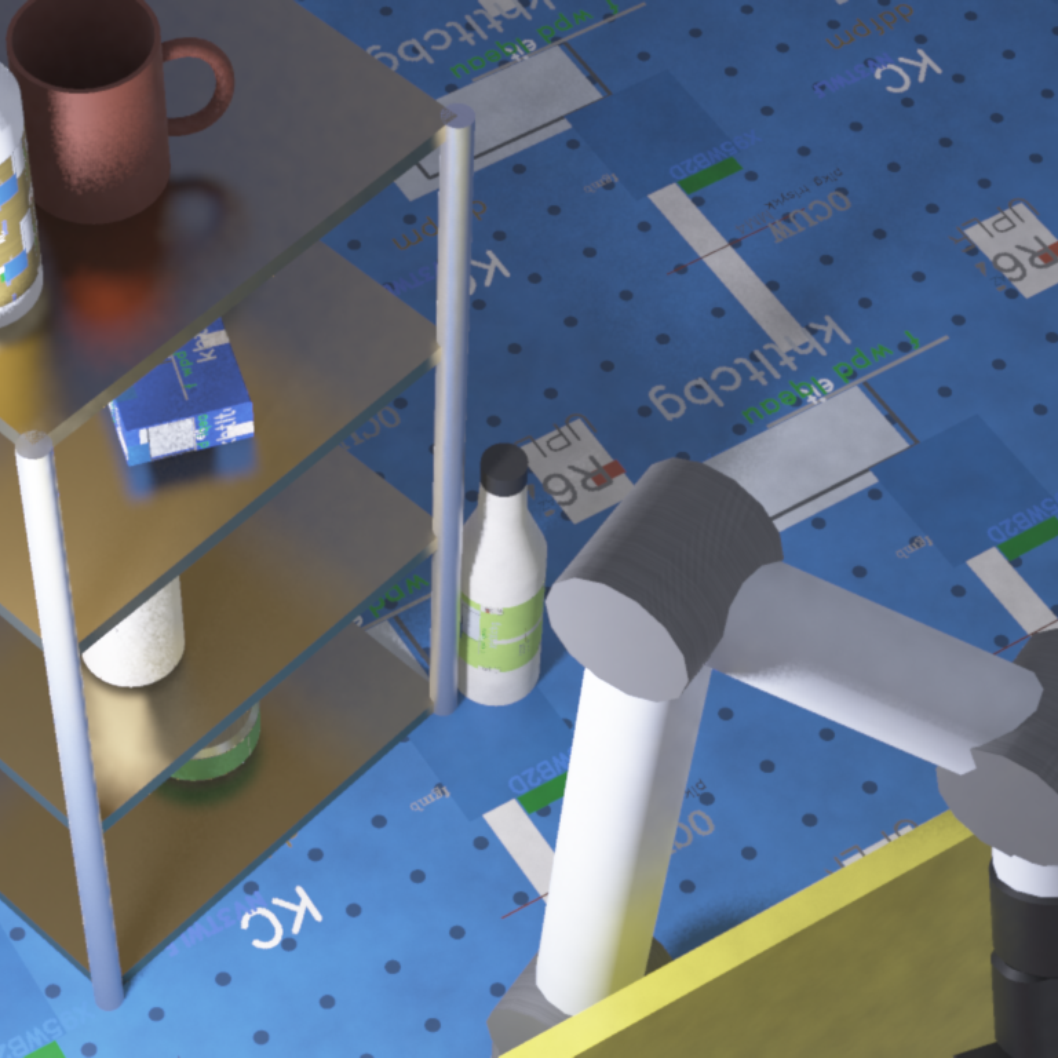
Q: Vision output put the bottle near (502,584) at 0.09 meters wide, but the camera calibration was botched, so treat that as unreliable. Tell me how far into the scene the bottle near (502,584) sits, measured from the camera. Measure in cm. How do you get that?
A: True size ≈ 5.3 cm
Edge pixels: (462, 572), (545, 575)
Apparent size = √((545 - 462)² + (575 - 572)²) = 83 px
Focal length ≈ 3420 px
Depth = focal length · true size / apparent size = 3420 · 5.3 / 83 = 218.4 cm
